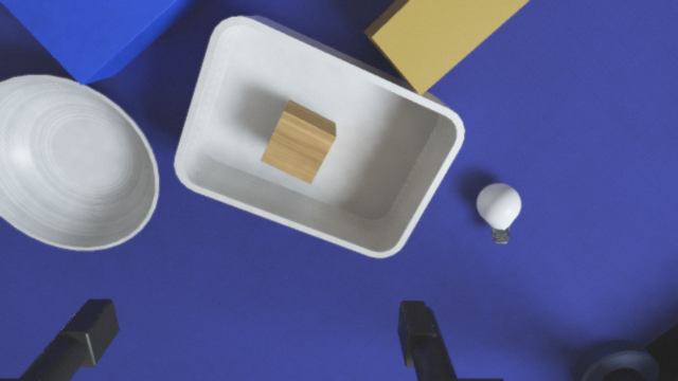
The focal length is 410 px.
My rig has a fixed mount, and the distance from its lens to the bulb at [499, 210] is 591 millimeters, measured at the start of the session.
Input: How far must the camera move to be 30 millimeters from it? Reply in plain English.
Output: That comes to 561 millimeters.
